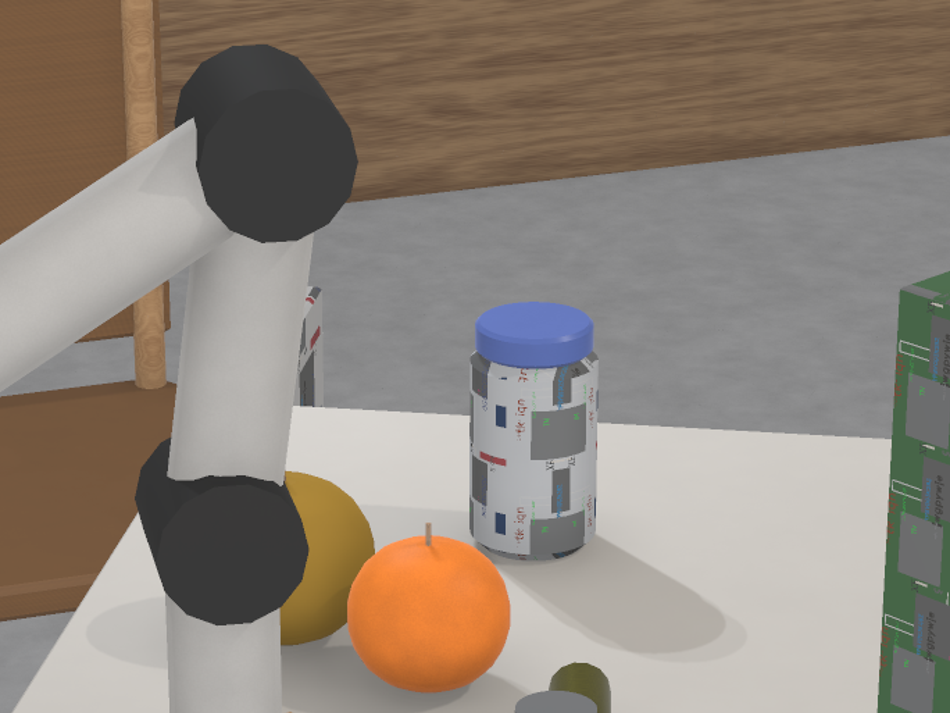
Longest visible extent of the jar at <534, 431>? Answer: 0.12 meters
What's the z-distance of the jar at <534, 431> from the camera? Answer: 1.57 meters
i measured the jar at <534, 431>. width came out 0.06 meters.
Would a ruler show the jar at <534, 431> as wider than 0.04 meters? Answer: Yes
